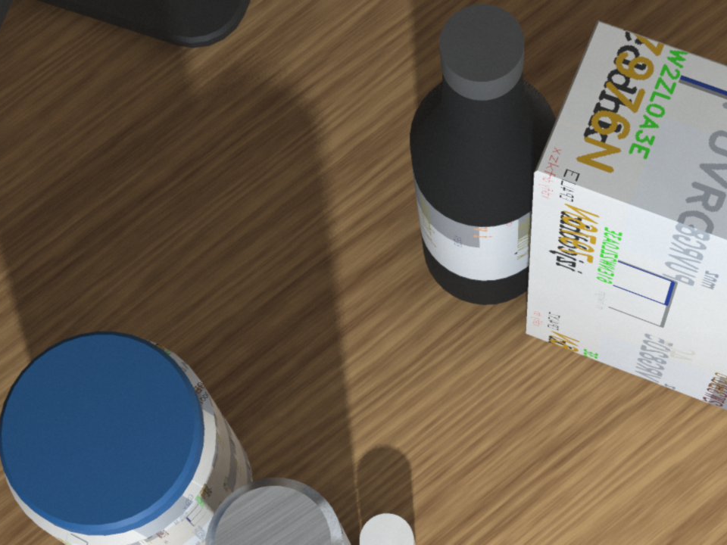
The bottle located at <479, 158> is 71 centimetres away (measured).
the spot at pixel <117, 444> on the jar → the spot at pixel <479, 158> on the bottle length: 17.7 centimetres
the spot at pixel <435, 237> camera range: 80 centimetres
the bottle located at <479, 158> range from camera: 71 centimetres
